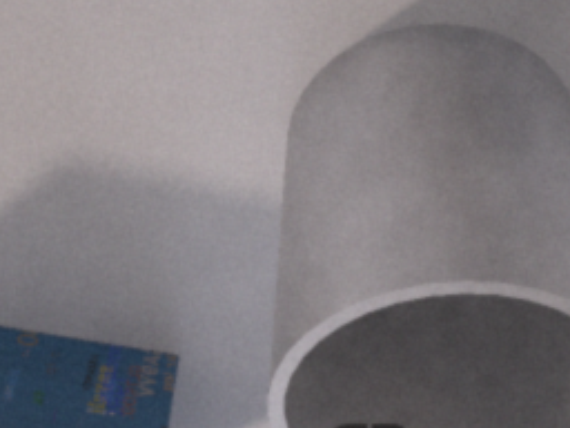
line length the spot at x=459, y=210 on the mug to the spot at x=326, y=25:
67 millimeters
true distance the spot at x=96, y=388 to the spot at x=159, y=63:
102 millimeters
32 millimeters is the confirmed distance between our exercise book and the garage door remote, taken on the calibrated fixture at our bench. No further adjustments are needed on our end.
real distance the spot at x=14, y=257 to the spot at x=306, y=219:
111 millimeters
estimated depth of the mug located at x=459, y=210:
181 millimeters
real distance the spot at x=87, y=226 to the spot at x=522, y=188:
129 millimeters
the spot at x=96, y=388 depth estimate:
292 millimeters
